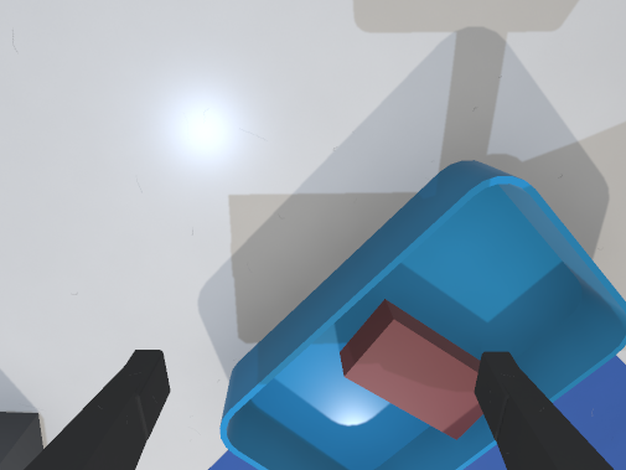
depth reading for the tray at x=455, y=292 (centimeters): 22.3
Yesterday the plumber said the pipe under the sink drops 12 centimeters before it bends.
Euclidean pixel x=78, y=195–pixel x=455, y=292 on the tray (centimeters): 19.2
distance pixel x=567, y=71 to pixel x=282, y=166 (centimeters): 13.8
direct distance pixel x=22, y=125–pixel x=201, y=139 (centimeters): 7.5
